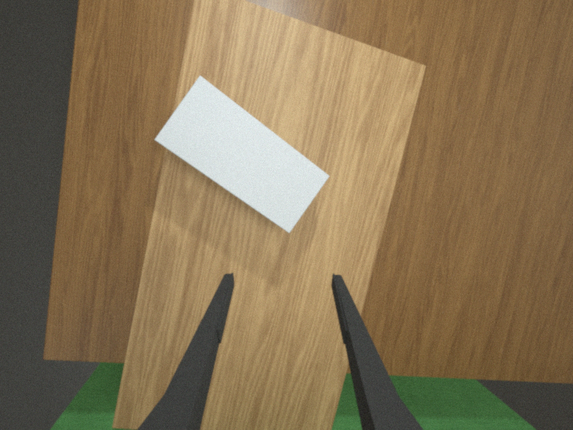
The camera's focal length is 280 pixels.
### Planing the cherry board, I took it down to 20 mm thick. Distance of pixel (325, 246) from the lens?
around 470 mm

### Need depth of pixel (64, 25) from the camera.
around 1112 mm

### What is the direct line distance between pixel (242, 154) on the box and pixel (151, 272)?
around 233 mm

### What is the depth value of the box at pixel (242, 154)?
around 356 mm

